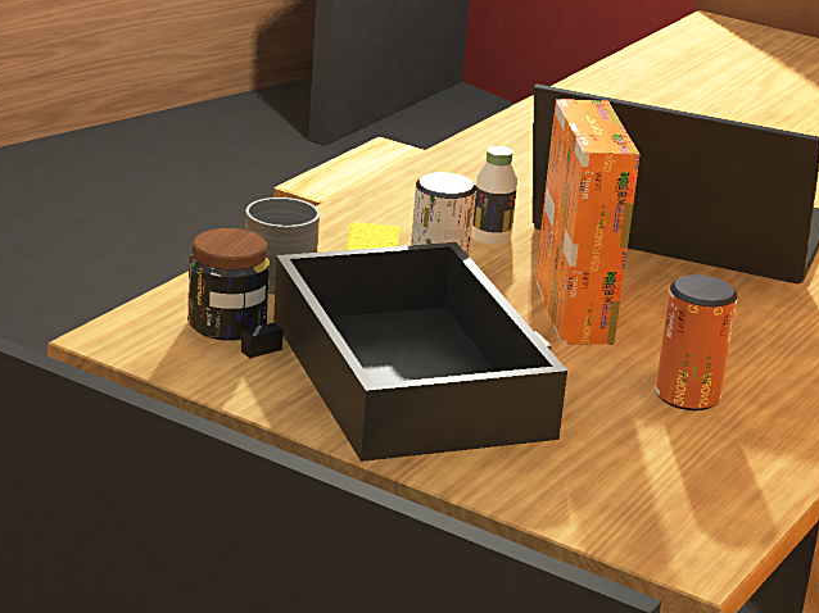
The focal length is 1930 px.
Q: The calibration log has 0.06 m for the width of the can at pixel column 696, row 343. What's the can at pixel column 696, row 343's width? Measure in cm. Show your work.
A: True size ≈ 6.0 cm (from the question)
No estimate is needed, so the answer is 6.0 cm.
